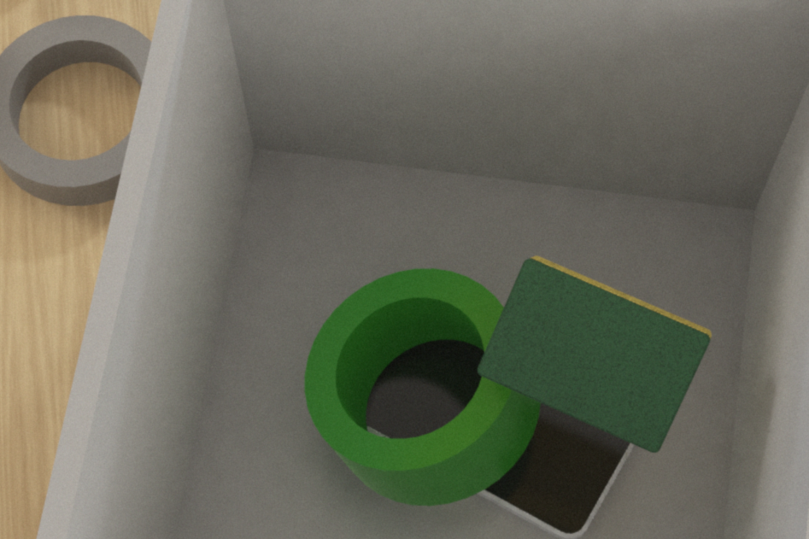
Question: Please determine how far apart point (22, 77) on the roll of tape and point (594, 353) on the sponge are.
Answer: About 385 millimetres.

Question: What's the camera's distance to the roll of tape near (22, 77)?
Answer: About 956 millimetres.

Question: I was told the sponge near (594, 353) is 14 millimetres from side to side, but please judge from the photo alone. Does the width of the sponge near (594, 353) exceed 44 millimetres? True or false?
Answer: True.

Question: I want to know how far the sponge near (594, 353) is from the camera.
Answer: About 759 millimetres.

